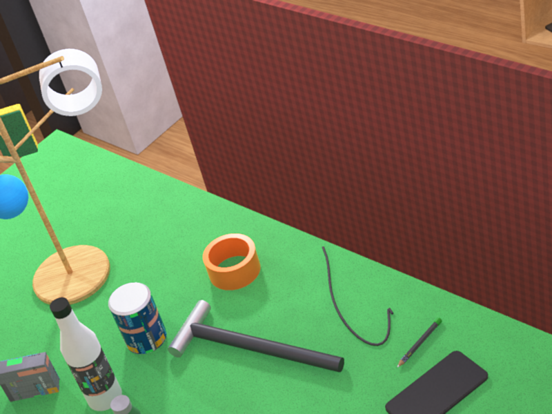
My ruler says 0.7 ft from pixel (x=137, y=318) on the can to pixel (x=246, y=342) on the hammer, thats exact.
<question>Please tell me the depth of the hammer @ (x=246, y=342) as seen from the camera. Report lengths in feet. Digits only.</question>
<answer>6.7</answer>
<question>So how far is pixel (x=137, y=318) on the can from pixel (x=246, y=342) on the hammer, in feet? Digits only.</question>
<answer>0.7</answer>
